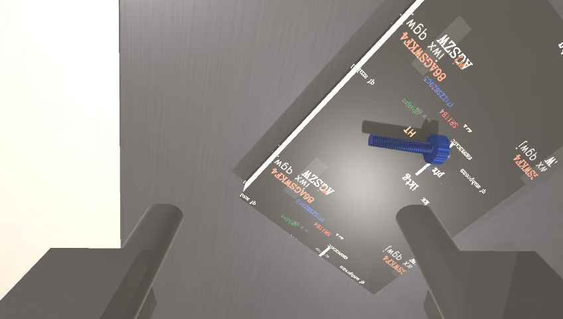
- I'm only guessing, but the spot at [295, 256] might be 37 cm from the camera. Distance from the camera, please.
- 27.6 cm
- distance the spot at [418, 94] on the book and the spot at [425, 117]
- 1.6 cm
